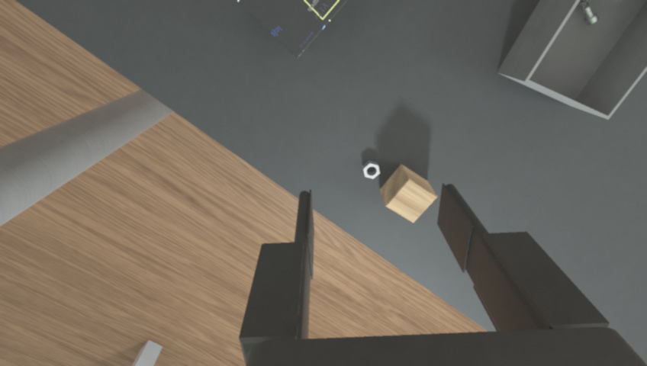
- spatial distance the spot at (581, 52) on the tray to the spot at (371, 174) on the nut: 0.223 metres.
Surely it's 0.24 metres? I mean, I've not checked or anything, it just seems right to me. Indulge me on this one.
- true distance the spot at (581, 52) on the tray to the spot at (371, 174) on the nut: 0.223 metres.
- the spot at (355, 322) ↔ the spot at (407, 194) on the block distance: 1.367 metres.
